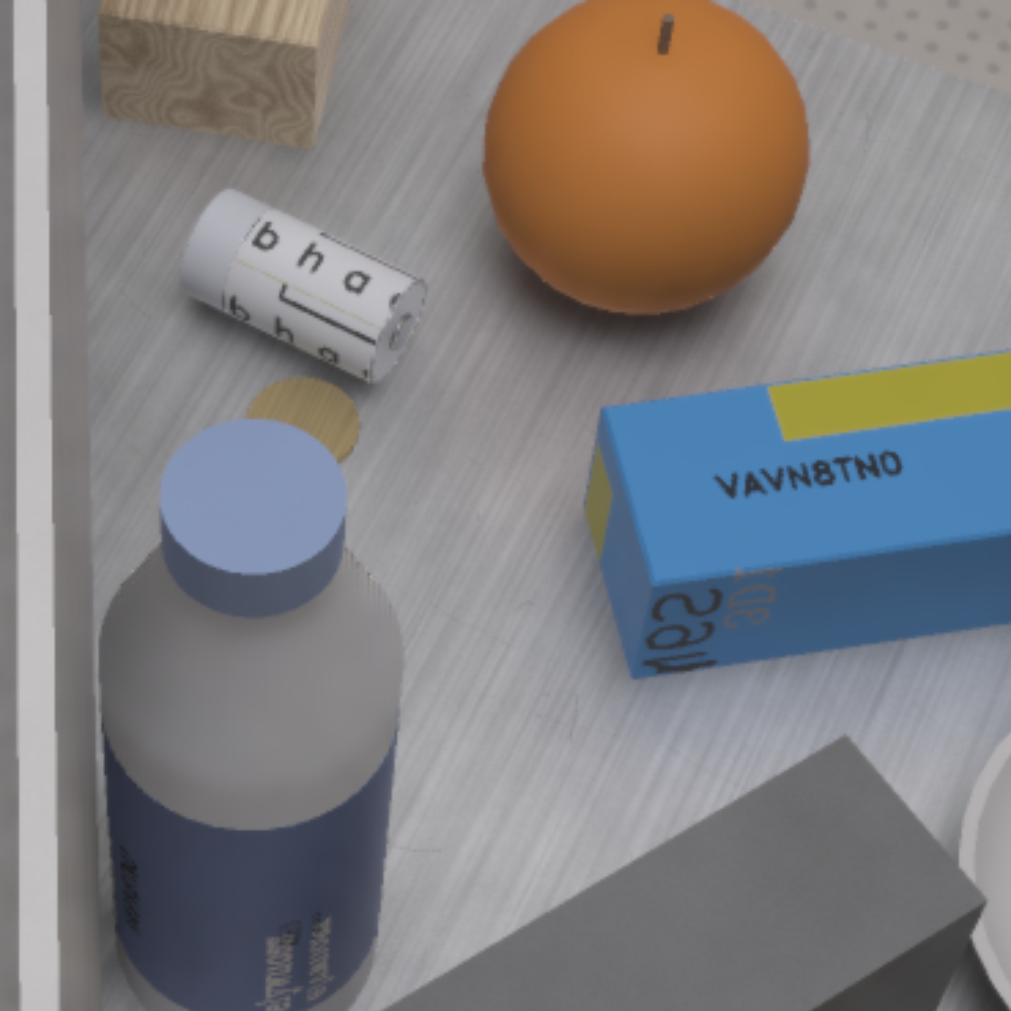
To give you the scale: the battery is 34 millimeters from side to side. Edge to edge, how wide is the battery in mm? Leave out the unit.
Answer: 34
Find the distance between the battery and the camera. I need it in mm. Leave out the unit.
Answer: 945
